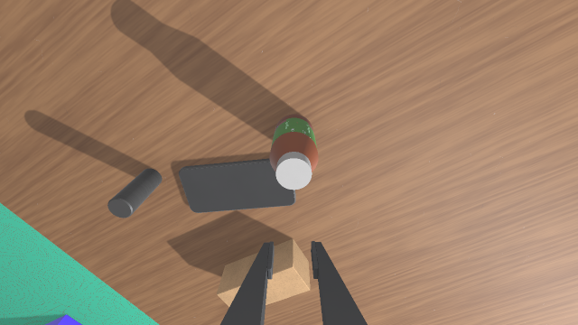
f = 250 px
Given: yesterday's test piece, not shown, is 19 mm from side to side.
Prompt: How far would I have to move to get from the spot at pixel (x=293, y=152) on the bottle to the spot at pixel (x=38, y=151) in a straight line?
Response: around 337 mm

